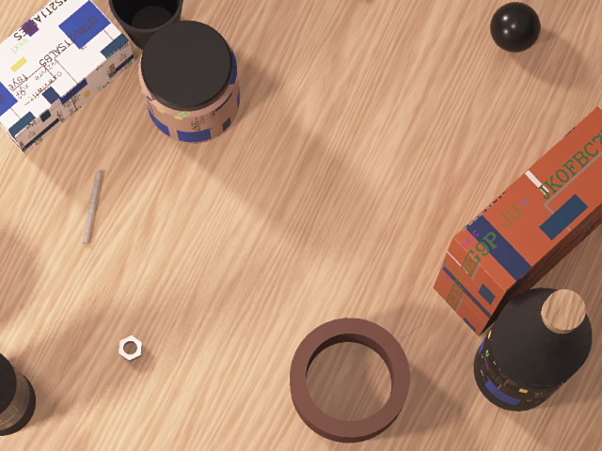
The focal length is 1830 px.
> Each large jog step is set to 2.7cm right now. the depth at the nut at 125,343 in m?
1.62 meters
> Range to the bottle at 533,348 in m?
1.4 meters
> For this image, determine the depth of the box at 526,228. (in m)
1.43 meters
